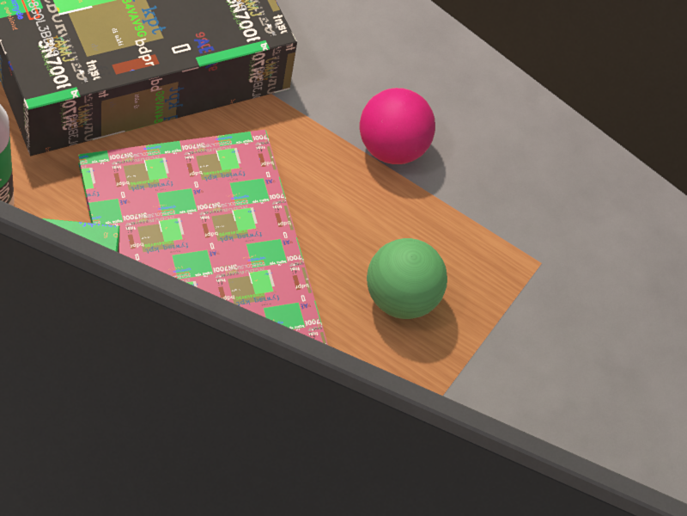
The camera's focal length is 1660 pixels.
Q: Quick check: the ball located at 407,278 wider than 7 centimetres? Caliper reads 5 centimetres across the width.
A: no
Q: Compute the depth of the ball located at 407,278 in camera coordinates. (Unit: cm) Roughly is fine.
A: approximately 103 centimetres
